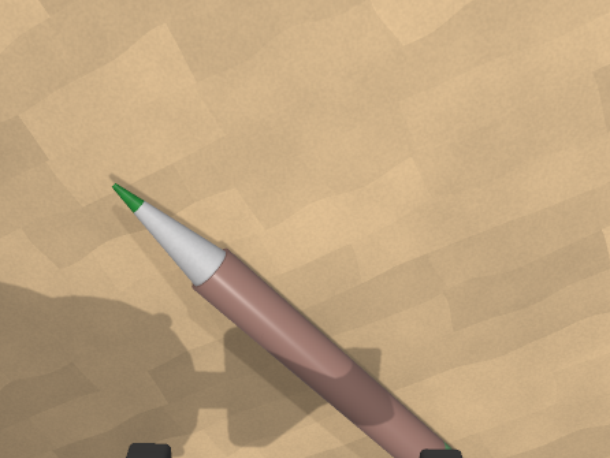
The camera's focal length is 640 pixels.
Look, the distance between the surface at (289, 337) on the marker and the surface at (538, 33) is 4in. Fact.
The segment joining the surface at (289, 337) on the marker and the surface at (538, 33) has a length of 4in.
